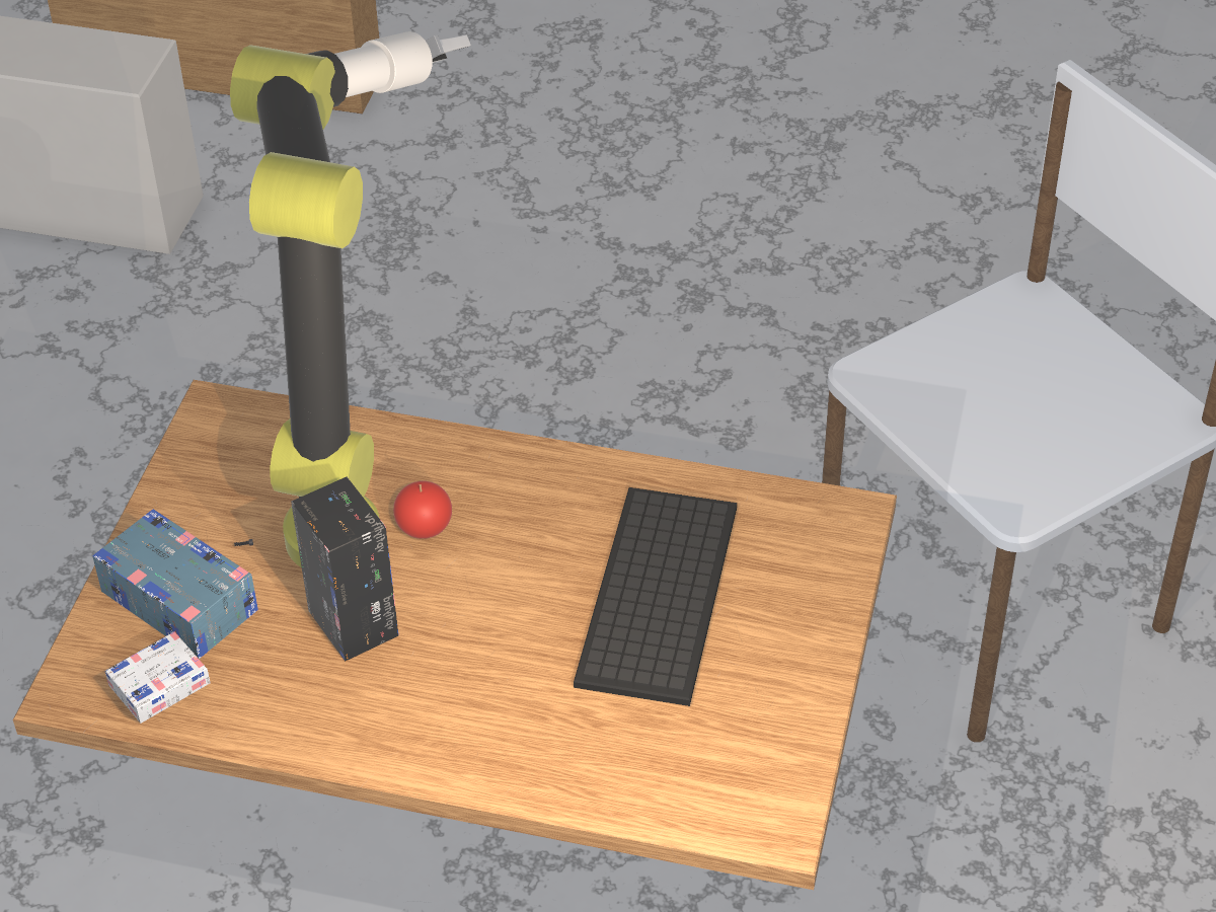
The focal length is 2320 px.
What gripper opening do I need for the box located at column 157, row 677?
0.09 m
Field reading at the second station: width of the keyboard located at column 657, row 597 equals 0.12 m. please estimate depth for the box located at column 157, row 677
2.35 m
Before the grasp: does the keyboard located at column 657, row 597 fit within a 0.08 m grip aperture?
nope
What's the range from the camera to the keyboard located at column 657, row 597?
2.43 m
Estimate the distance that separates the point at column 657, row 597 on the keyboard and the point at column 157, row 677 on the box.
0.52 m
